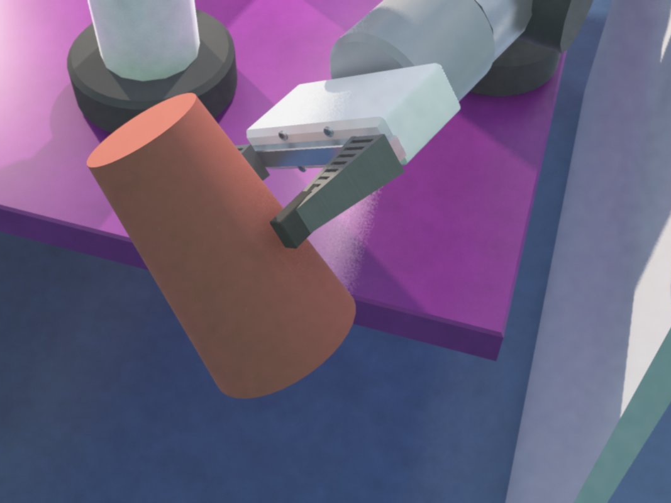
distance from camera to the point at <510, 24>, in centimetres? 44.1 centimeters
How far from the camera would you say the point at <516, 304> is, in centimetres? 140.9 centimeters
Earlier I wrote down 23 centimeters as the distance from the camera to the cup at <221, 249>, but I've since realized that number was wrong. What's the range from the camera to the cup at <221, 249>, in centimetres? 33.9 centimeters
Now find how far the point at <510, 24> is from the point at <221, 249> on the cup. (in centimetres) 20.1 centimeters
